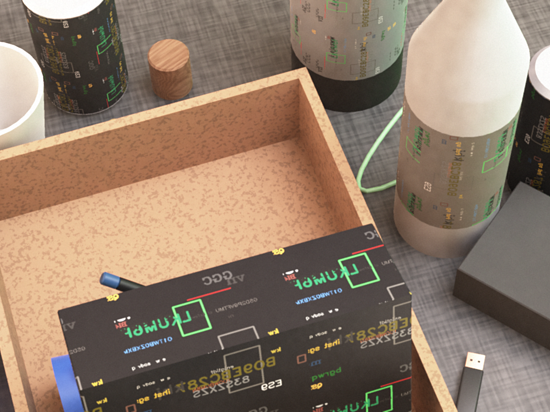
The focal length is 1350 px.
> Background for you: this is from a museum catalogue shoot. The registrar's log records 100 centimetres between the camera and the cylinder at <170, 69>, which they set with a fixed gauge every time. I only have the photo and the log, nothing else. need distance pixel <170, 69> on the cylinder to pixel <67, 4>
roughly 10.3 centimetres
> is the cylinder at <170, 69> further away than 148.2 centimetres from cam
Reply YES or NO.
NO
